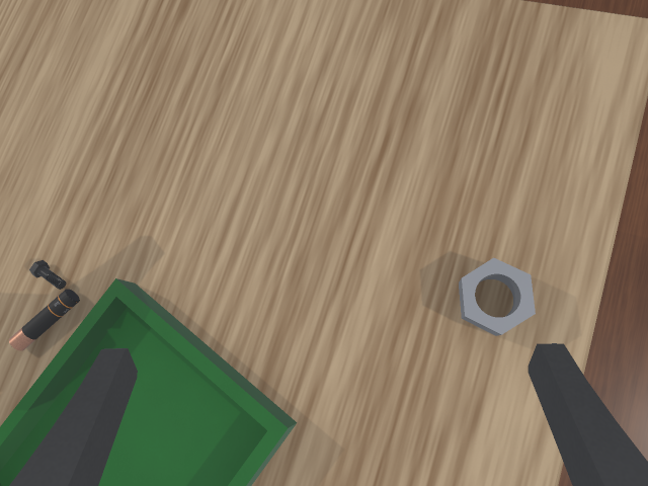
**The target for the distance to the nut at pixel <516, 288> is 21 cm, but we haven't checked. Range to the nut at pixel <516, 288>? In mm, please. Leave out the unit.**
231

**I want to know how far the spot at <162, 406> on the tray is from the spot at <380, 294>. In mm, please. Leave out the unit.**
133

